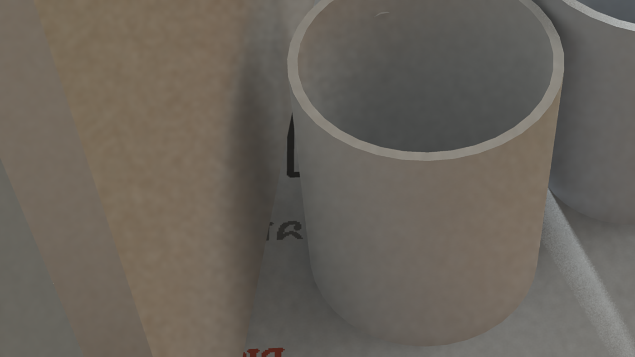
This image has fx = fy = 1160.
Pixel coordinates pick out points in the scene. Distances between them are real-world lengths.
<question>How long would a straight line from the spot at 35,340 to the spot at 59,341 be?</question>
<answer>About 0.8 centimetres.</answer>
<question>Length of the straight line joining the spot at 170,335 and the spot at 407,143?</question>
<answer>About 15.7 centimetres.</answer>
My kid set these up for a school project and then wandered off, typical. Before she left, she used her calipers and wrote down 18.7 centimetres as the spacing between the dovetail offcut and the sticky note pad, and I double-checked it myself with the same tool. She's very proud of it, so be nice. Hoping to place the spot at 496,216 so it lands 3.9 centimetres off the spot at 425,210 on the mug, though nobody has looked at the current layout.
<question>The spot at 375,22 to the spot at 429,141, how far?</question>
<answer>About 6.4 centimetres.</answer>
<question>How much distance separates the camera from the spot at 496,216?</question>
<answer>About 33.7 centimetres.</answer>
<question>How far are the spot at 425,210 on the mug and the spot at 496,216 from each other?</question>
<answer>About 2.4 centimetres.</answer>
